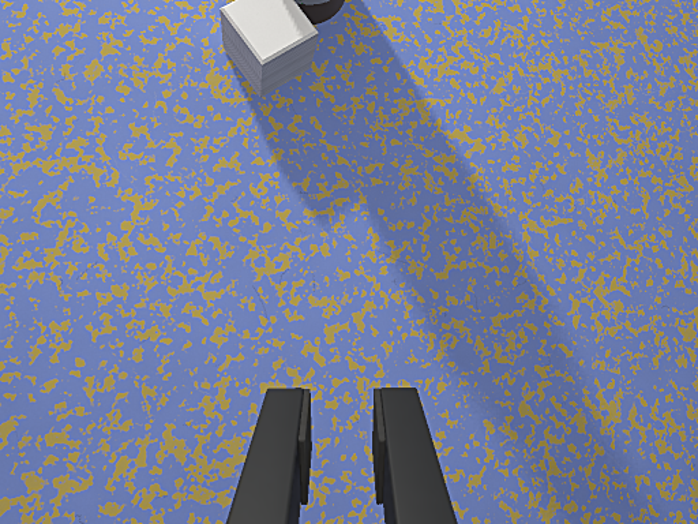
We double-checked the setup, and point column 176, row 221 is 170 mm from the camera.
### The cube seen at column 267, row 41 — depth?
Approximately 163 mm.

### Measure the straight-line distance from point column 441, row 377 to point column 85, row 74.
Approximately 167 mm.

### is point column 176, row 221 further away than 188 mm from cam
No.

